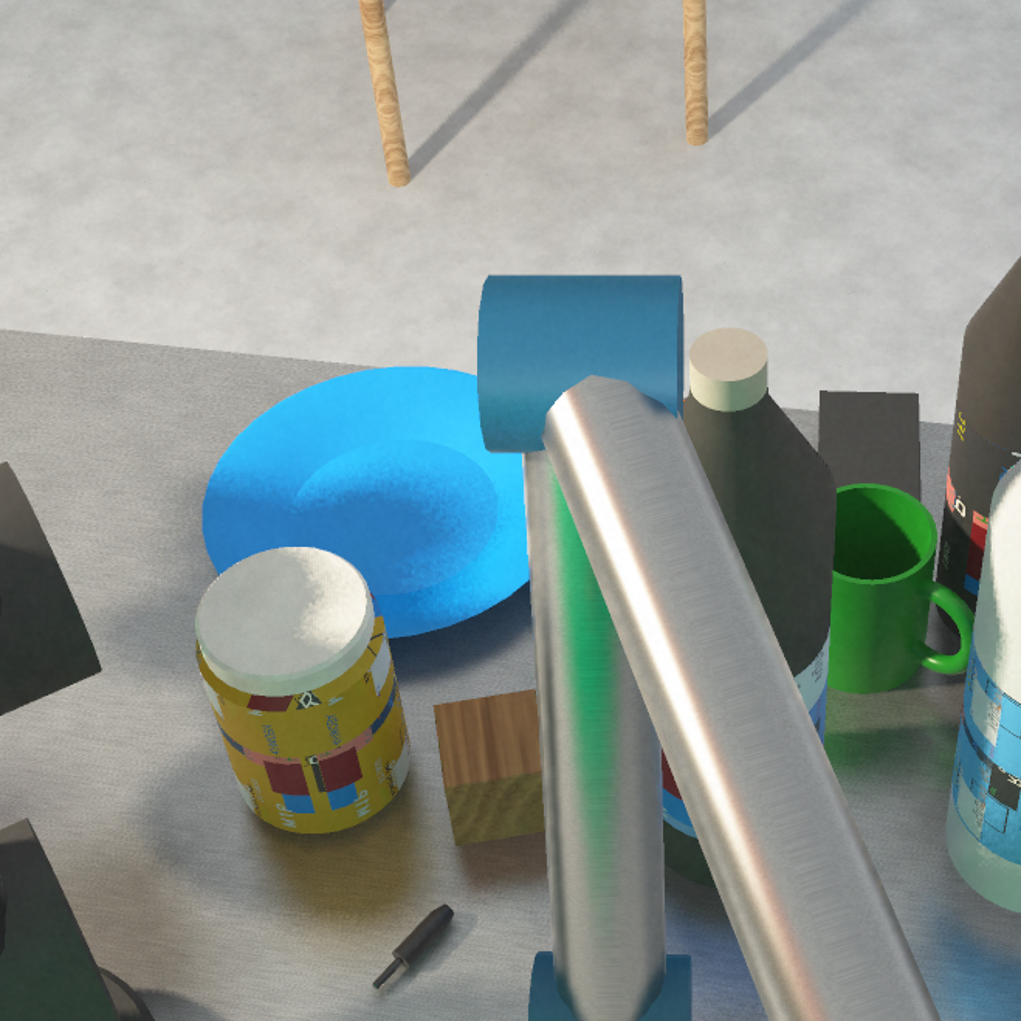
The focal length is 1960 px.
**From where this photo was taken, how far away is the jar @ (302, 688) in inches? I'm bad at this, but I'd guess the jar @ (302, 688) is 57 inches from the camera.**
Looks like 35.3 inches.

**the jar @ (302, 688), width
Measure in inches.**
About 3.3 inches.

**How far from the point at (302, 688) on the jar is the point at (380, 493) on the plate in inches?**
Around 10 inches.

